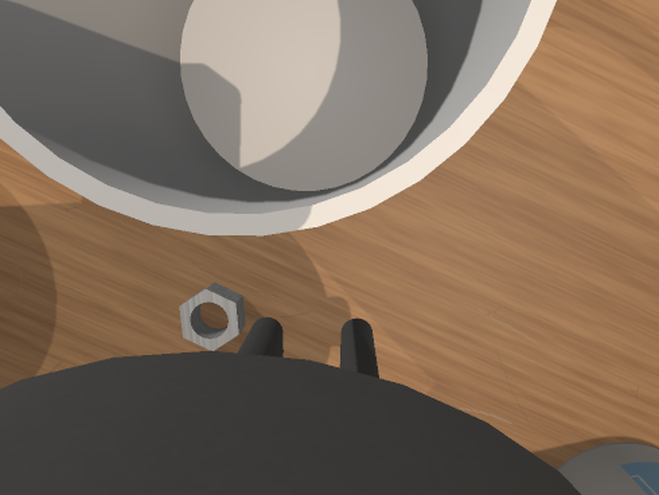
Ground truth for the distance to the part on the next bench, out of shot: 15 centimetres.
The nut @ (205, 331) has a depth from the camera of 15.9 centimetres.
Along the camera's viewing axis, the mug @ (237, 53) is 14.4 centimetres out.
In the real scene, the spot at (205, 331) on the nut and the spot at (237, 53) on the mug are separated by 9.5 centimetres, point to point.
